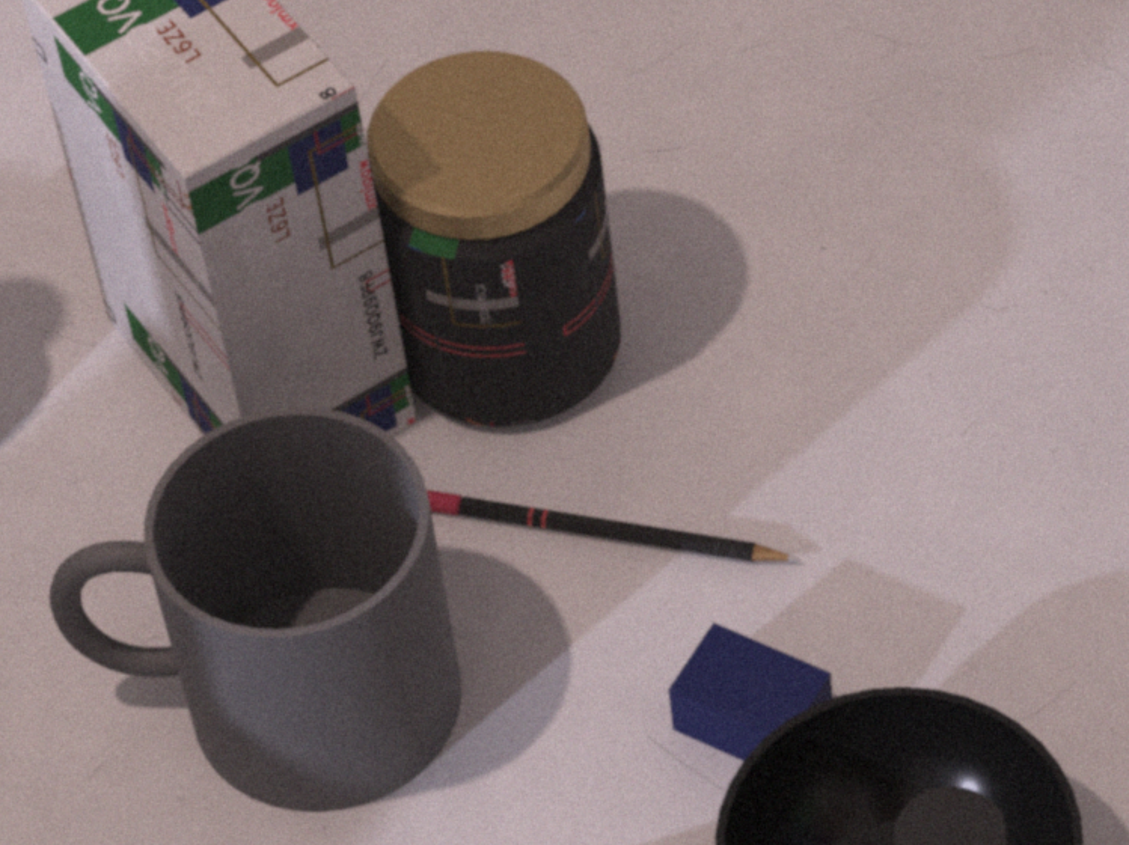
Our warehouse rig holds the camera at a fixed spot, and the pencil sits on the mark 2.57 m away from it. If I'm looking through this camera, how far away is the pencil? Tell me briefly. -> 2.57 m, going by the figure you gave.
